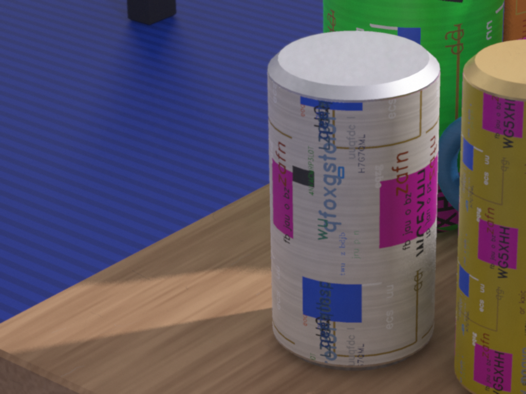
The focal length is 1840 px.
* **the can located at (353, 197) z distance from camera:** 694 mm
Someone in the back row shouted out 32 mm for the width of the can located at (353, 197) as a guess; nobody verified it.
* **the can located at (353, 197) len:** 134 mm
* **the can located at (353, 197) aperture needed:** 65 mm
